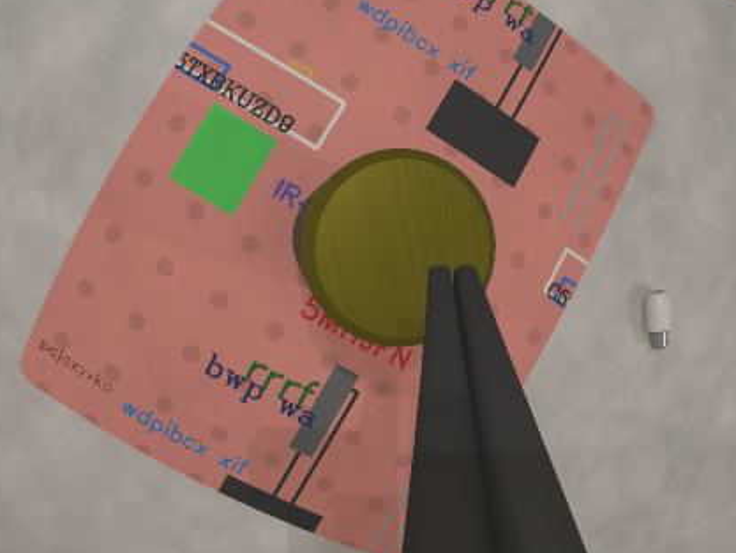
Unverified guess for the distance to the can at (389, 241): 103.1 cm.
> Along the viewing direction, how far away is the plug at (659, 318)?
About 31.2 cm.
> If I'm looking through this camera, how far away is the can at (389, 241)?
About 16.8 cm.
